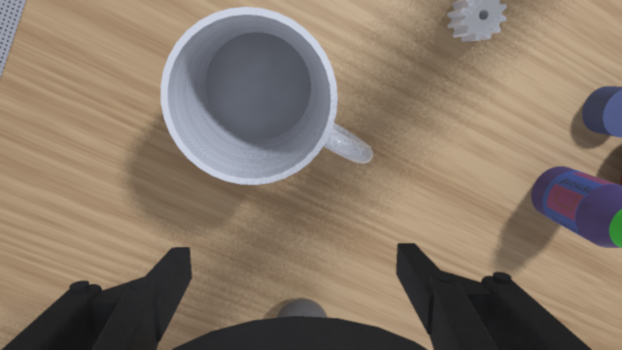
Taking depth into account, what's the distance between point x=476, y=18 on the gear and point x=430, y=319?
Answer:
22.9 cm
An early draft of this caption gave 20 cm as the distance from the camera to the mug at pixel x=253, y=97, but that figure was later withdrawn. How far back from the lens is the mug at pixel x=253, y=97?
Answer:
29.3 cm
